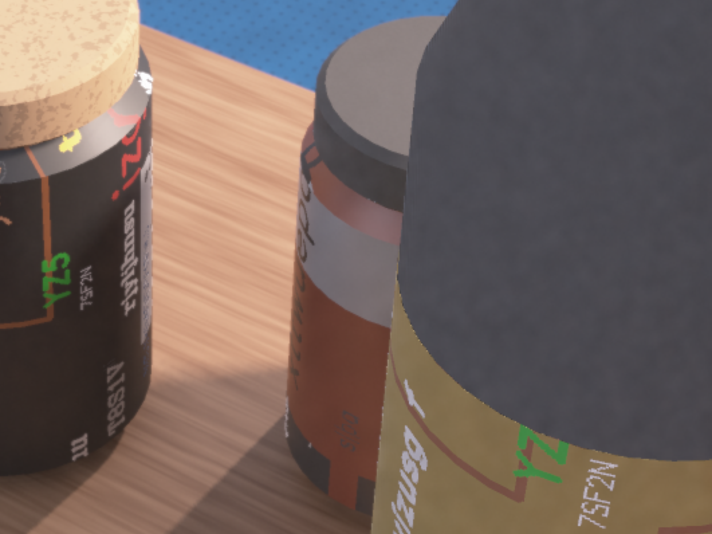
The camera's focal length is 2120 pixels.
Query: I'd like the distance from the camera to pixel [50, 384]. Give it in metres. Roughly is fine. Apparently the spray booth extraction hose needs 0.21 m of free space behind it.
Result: 0.48
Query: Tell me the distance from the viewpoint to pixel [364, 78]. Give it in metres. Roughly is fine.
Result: 0.45
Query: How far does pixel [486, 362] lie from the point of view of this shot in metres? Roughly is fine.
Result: 0.31
